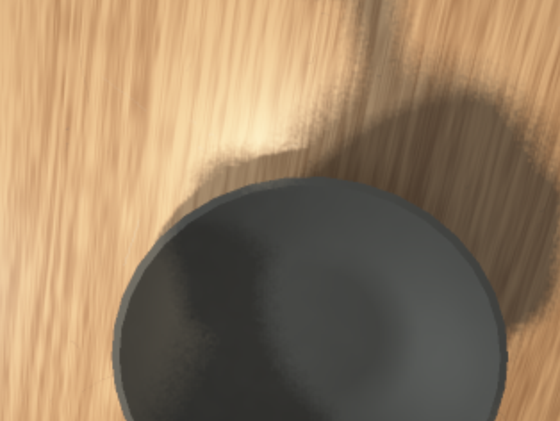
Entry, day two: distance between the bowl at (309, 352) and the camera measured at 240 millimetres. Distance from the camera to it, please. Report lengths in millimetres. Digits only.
240
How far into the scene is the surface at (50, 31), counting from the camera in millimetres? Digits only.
218
